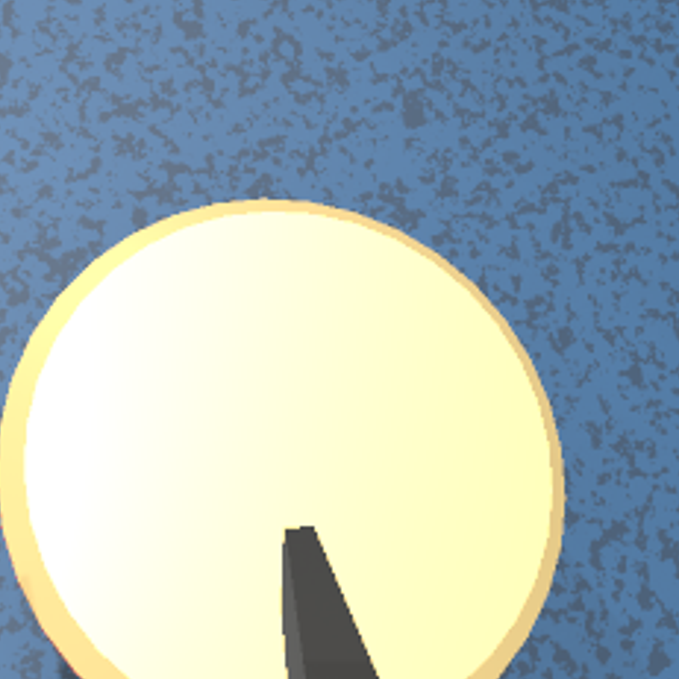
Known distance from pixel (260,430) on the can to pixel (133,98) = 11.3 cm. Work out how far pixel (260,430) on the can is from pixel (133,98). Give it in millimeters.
113
